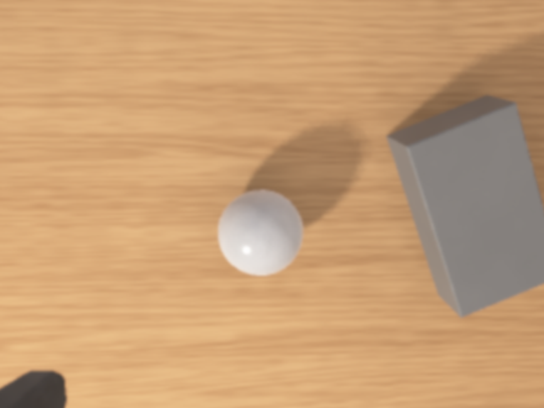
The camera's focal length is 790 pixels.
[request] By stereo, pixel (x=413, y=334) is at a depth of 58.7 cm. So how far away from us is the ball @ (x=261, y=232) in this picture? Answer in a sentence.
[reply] The camera is separated from the ball @ (x=261, y=232) by 49.5 cm.
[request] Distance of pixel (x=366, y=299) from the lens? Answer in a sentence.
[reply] Seen from the camera, pixel (x=366, y=299) lies at a depth of 57.5 cm.
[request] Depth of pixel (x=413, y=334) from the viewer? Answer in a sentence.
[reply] Measured from the camera, pixel (x=413, y=334) is 58.7 cm away.
